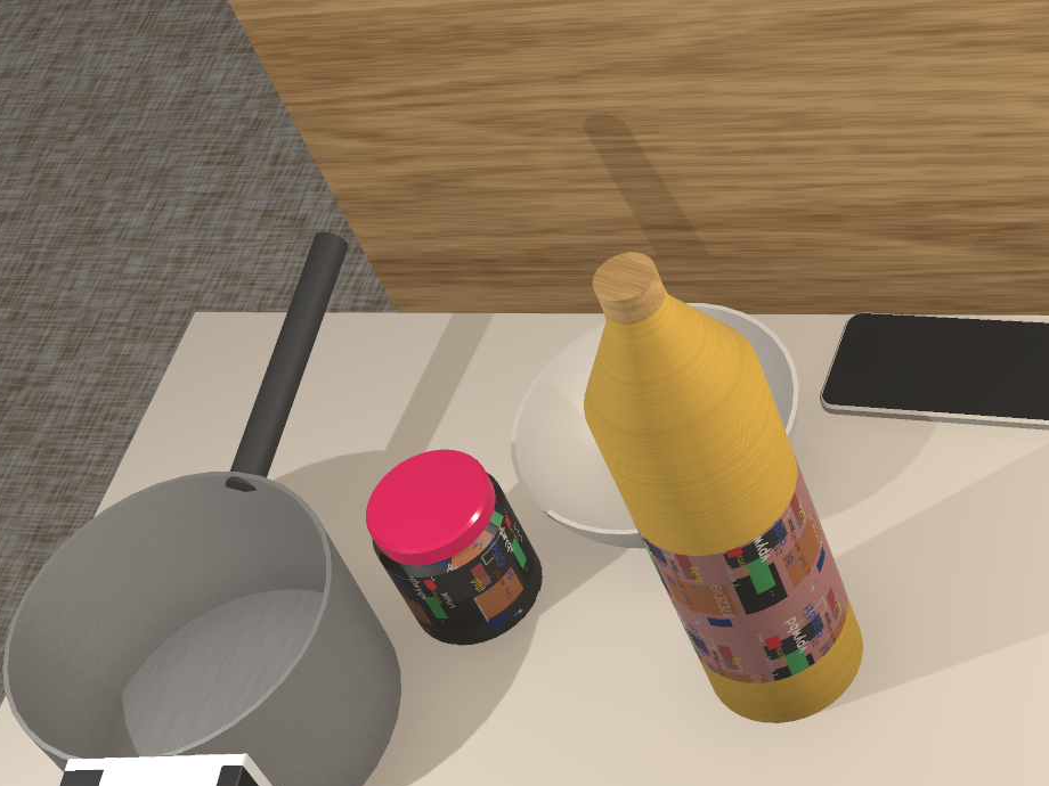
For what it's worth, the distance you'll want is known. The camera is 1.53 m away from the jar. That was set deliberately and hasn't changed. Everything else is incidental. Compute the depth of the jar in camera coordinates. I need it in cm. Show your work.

Depth: about 153.0 cm (your figure)
There's nothing to calculate: the depth is 153.0 cm.
